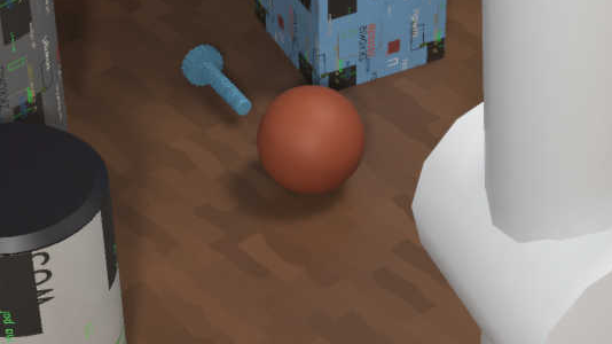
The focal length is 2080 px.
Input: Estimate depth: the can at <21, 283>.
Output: 74 cm
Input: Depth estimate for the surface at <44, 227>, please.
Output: 74 cm
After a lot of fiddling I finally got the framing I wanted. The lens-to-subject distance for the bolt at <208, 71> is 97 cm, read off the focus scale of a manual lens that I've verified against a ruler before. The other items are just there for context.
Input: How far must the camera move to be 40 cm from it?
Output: 57 cm
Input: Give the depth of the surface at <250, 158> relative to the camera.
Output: 94 cm
